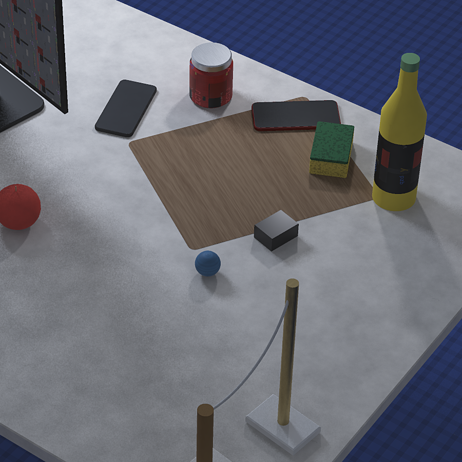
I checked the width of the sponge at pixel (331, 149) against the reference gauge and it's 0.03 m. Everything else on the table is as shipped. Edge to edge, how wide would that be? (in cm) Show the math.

Actual size ≈ 3.0 cm (given)
Answer: 3.0 cm
